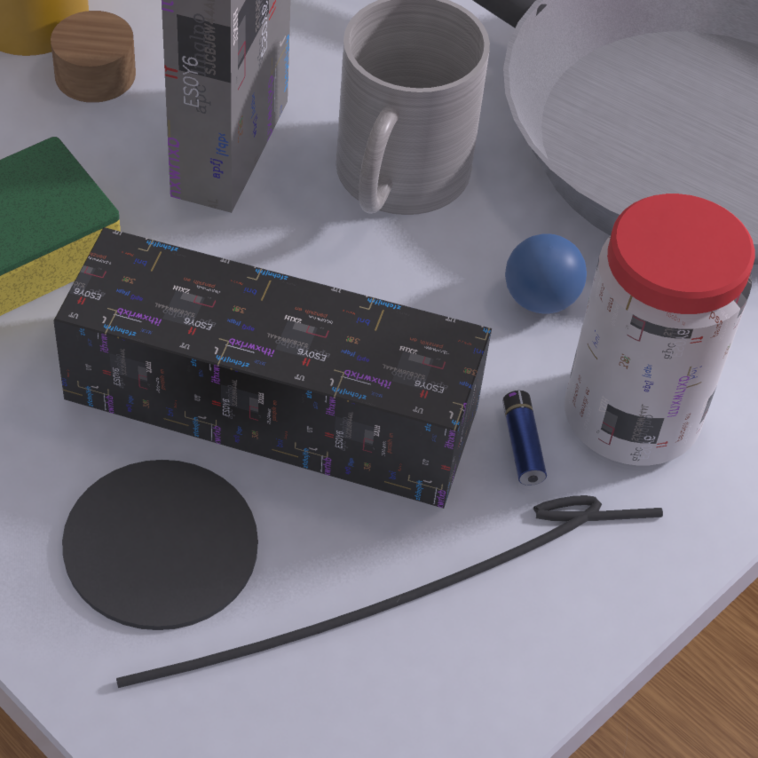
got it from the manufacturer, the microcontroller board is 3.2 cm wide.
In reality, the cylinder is 4.9 cm wide.
